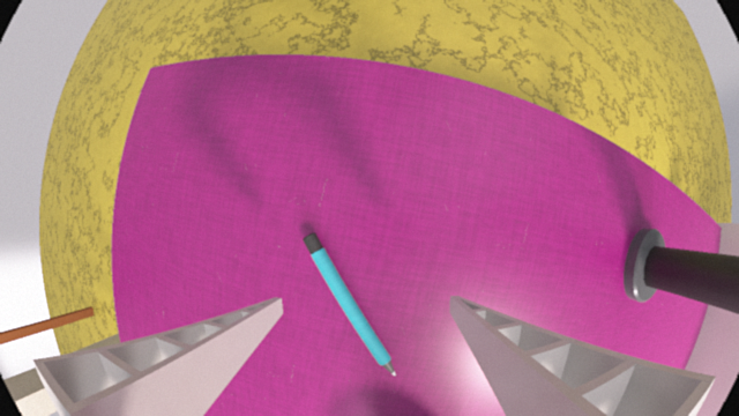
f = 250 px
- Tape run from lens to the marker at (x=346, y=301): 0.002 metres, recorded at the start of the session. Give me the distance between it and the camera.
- 0.002 metres can't be right. It looks like about 0.185 metres.
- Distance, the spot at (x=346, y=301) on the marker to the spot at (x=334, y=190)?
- 0.088 metres
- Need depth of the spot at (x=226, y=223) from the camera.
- 0.205 metres
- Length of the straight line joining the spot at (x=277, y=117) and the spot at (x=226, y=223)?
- 0.107 metres
